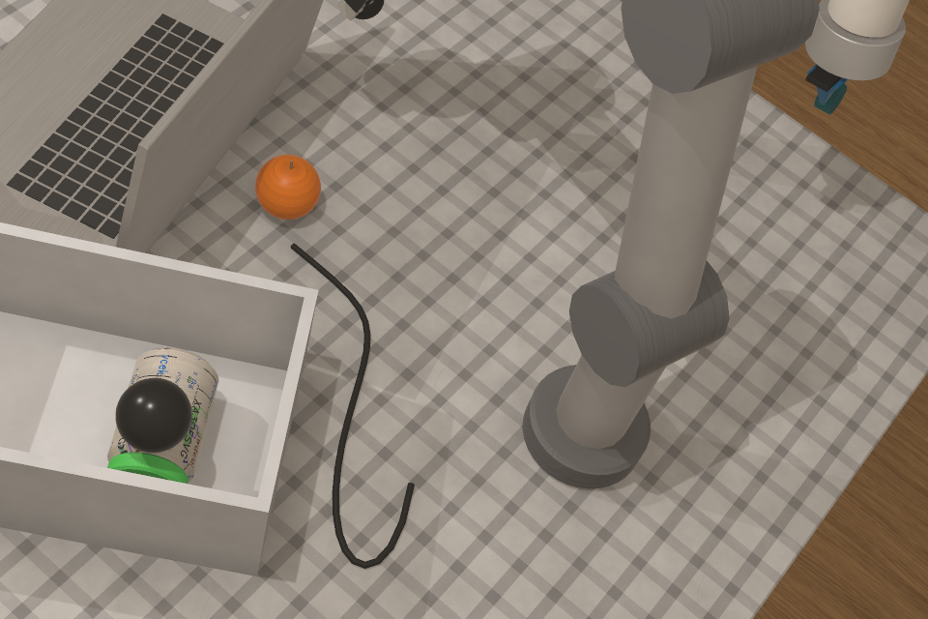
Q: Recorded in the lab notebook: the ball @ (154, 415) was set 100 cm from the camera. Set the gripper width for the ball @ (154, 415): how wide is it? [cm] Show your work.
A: Depth = 100.0 cm (as stated)
Edges: (126, 442), (180, 388)
Apparent size = √((180 − 126)² + (442 − 388)²) = 76 px
Focal length ≈ 1350 px
True size = depth × apparent size / focal length = 100.0 × 76 / 1350 = 5.6 cm
